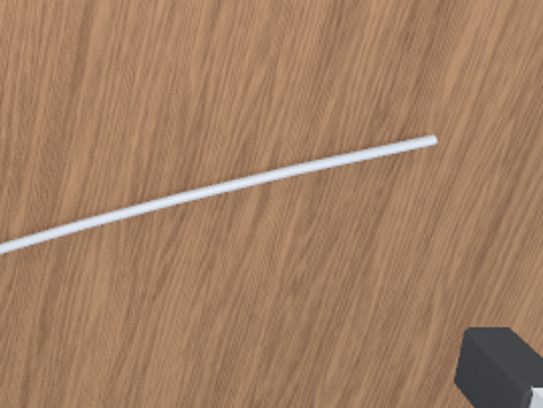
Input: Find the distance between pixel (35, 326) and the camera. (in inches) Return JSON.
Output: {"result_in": 14.8}
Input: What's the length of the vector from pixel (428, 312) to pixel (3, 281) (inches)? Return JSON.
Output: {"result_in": 11.4}
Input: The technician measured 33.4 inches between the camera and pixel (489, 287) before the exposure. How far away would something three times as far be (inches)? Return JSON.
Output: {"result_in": 100.2}
